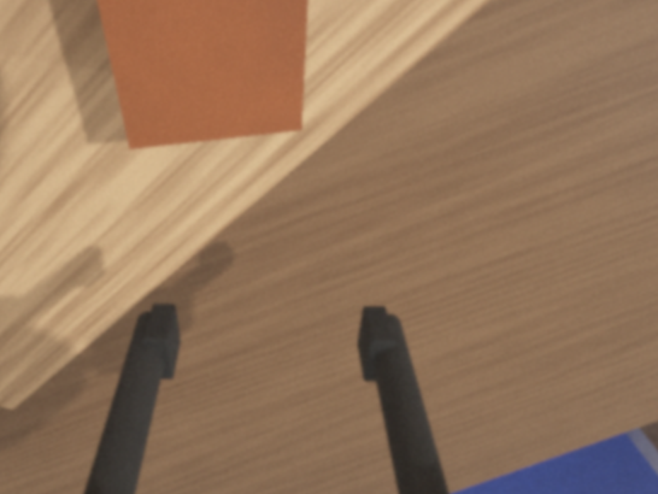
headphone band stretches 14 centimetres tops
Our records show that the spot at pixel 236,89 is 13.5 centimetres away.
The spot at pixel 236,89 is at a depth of 13.5 centimetres.
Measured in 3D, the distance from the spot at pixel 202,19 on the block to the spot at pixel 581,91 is 19.3 centimetres.
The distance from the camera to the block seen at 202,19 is 12 centimetres.
